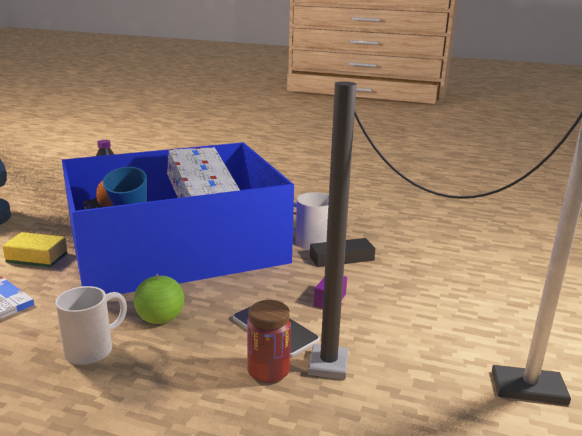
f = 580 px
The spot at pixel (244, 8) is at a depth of 425.9 centimeters.
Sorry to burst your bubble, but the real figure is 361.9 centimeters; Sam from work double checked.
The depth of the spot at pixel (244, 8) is 361.9 centimeters.
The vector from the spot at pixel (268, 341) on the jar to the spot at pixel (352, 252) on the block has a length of 35 centimeters.
